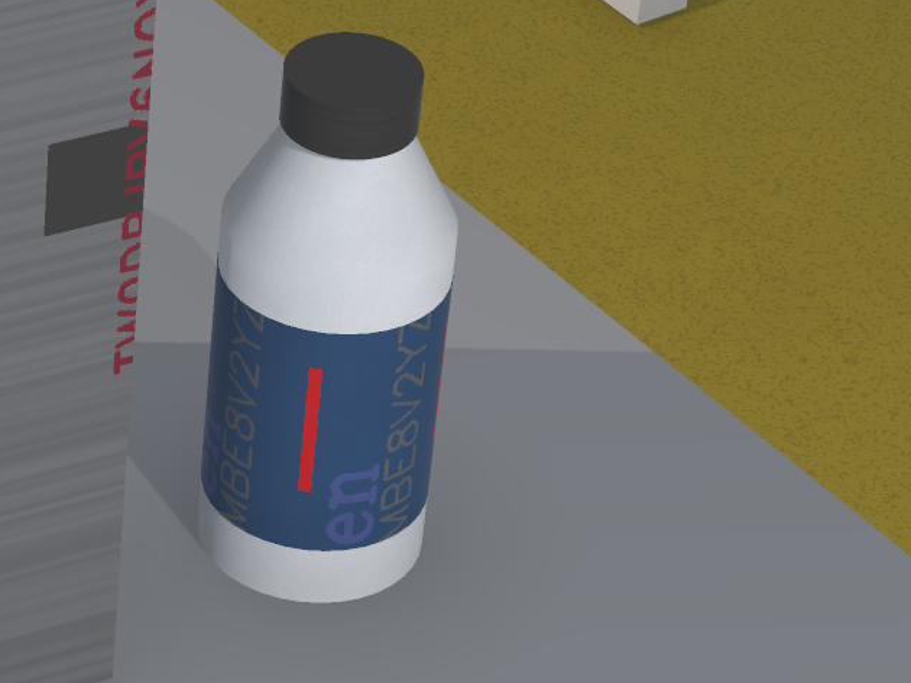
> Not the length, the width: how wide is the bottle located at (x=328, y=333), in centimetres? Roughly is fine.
5 cm
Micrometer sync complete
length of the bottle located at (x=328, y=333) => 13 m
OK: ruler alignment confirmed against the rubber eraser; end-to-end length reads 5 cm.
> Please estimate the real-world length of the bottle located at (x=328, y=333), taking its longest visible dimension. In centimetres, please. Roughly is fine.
About 13 cm, going by the photo. Is 13 m a typo?
